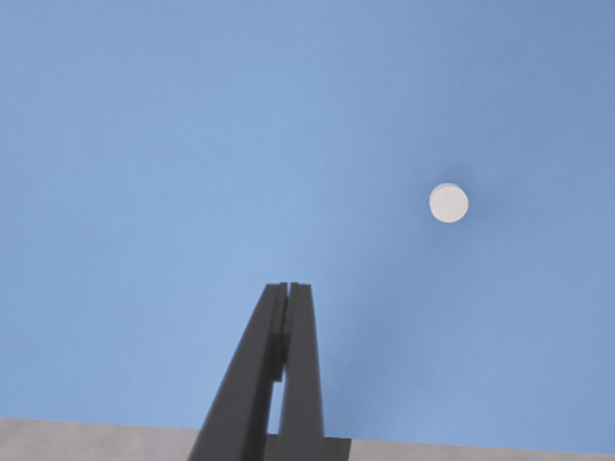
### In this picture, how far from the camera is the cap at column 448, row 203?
about 26.1 centimeters

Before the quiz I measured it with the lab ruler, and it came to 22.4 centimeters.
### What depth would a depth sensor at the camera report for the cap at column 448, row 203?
22.4 centimeters

